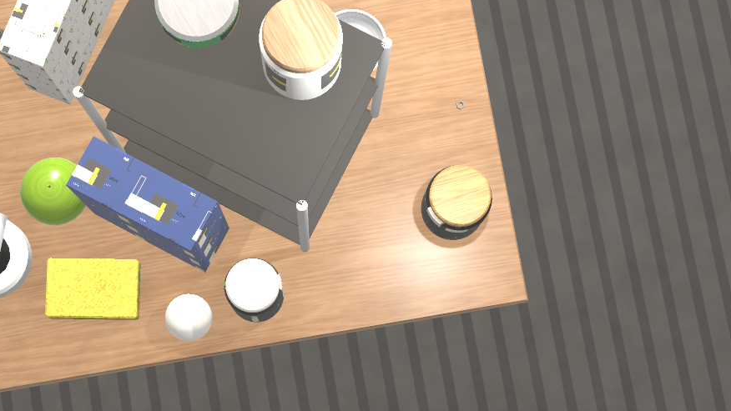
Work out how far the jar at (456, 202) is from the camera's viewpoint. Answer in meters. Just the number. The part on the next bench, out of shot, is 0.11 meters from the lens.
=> 1.83
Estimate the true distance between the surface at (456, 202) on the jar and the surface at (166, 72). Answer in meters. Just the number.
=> 0.41
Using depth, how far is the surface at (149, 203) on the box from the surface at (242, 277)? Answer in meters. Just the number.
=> 0.15
